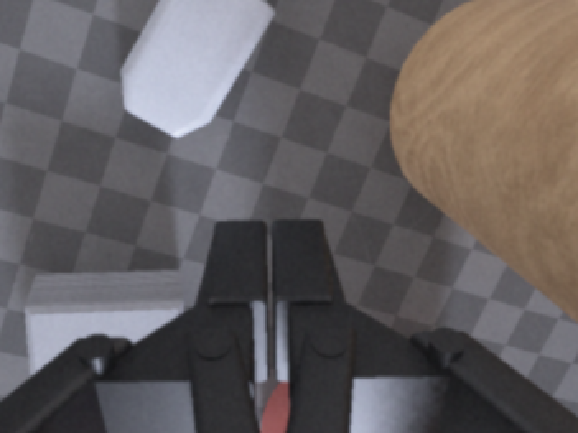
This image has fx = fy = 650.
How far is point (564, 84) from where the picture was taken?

about 93 millimeters

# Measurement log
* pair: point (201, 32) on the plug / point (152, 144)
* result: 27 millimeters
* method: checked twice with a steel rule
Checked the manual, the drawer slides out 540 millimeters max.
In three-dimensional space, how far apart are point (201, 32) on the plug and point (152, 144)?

27 millimeters

